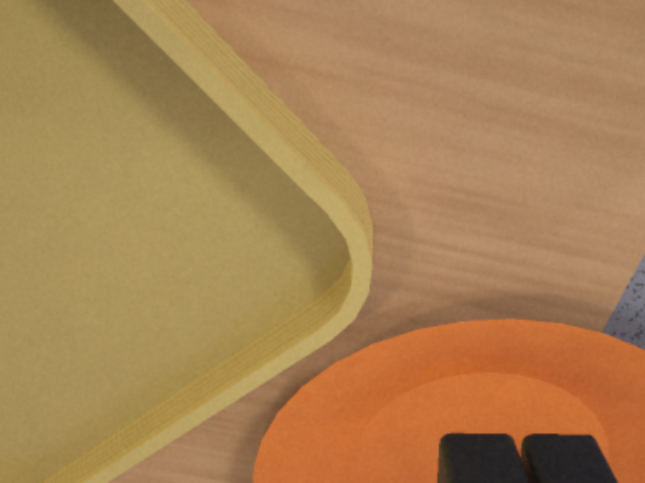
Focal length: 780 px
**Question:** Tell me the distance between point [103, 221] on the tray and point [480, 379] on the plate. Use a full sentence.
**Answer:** Measured in 3D, the distance from point [103, 221] on the tray to point [480, 379] on the plate is 13.9 cm.

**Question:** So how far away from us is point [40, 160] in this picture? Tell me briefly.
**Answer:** Along the camera's viewing axis, point [40, 160] is 23.4 cm out.

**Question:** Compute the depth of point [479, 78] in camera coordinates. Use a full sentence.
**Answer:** Relative to the camera, point [479, 78] sits at a depth of 21.5 cm.

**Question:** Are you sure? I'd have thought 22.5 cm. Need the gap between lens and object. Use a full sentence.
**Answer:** Relative to the camera, point [479, 78] sits at a depth of 21.5 cm.

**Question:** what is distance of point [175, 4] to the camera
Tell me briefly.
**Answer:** The distance from the camera to point [175, 4] is 20.1 cm.

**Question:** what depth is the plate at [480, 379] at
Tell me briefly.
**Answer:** The depth of the plate at [480, 379] is 27.2 cm.

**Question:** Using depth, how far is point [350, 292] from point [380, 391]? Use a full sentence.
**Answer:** Taking depth into account, point [350, 292] and point [380, 391] are 5.6 cm apart.

